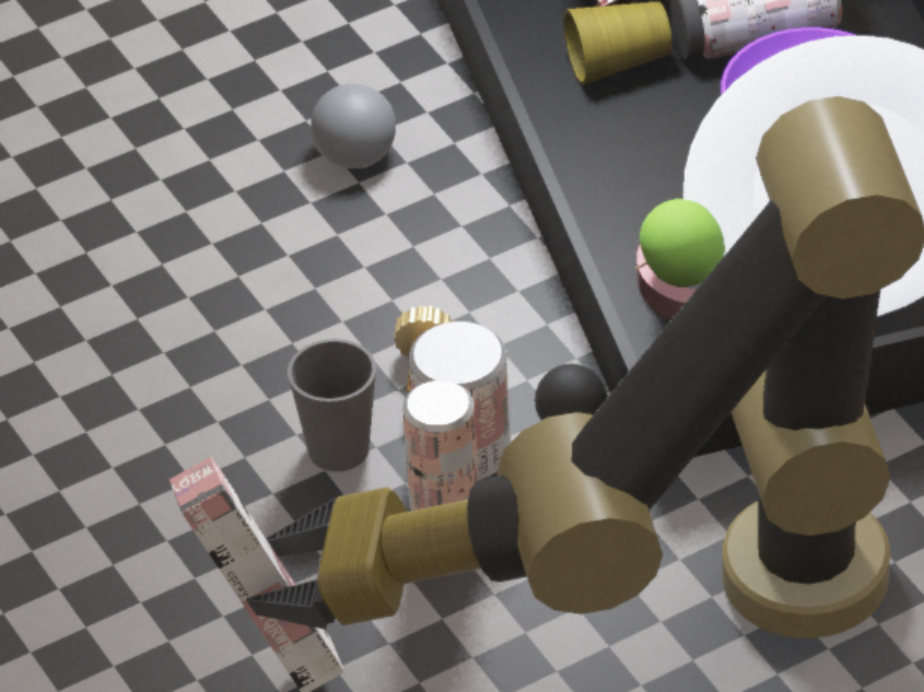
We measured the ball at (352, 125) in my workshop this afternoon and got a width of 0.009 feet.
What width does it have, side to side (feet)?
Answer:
It looks closer to 0.2 feet, so I'd double-check that 0.009 feet.
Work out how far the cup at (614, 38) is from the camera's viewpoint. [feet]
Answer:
12.1 feet
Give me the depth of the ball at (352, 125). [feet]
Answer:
11.8 feet
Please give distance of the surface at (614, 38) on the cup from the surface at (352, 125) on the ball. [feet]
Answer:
0.8 feet
